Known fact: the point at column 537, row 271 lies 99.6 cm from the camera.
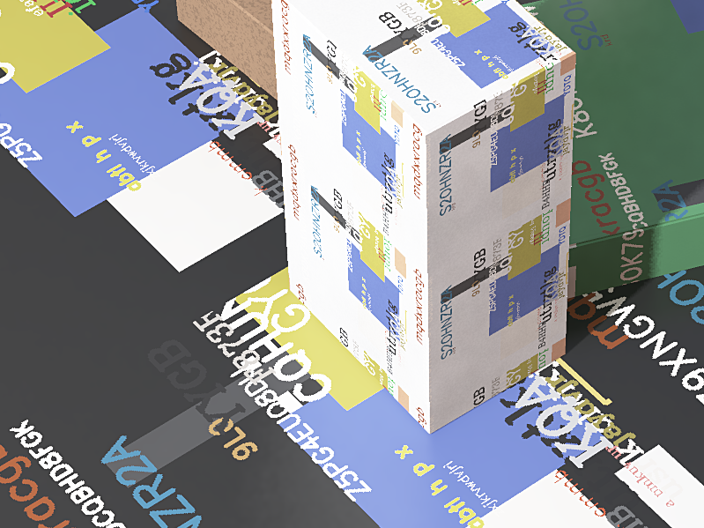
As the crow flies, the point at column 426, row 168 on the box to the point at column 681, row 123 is 17.4 cm.
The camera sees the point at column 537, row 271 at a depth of 99.6 cm.
